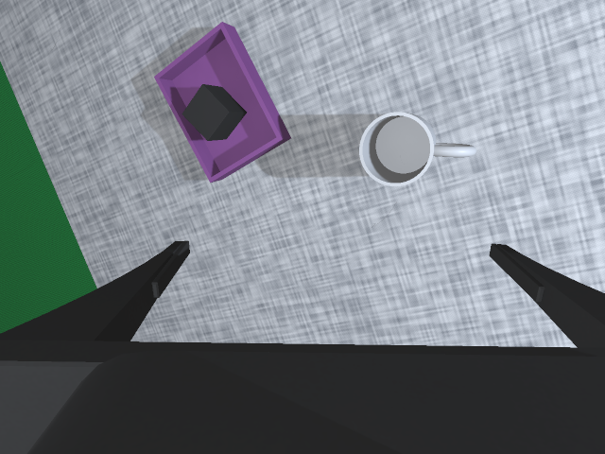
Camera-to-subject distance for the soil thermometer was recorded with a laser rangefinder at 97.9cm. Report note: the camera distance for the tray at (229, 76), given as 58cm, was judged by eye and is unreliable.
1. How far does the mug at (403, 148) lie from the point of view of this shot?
43.4cm
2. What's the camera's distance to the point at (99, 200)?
59.8cm
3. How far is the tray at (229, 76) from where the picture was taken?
48cm
